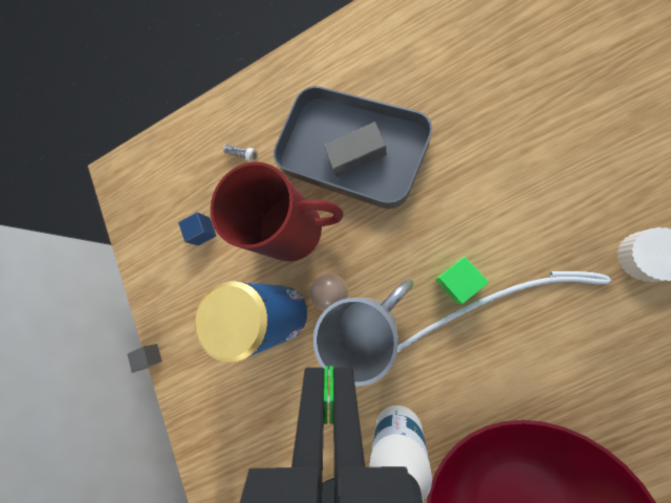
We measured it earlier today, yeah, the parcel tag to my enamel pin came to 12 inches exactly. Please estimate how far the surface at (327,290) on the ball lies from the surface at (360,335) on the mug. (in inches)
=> 2.7 inches.
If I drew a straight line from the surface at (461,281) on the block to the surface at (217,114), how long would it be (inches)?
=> 15.5 inches.
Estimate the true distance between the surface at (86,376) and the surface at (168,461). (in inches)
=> 9 inches.
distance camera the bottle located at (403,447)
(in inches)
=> 9.3 inches.
